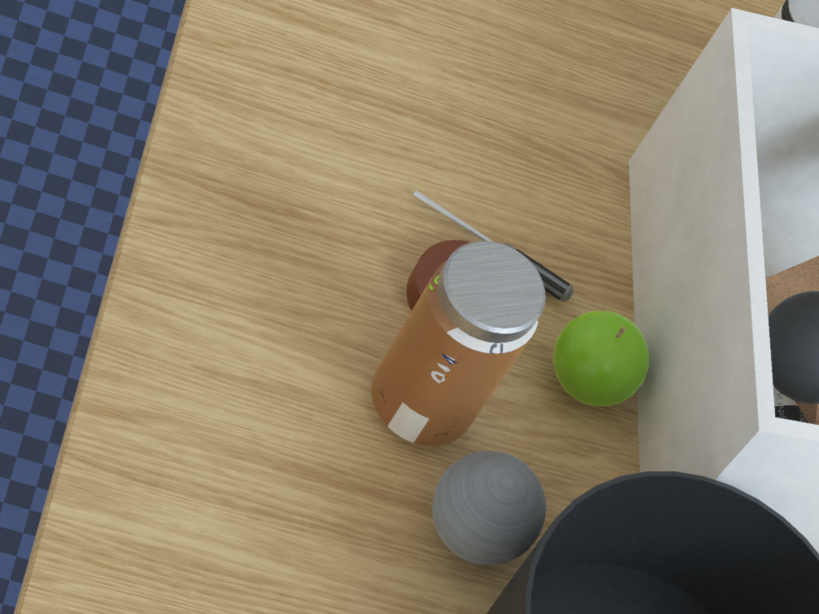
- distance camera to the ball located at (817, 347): 4.6ft.
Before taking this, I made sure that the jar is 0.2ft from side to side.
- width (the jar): 0.2ft.
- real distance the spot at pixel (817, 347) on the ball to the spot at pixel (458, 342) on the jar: 0.7ft.
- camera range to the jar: 4.2ft.
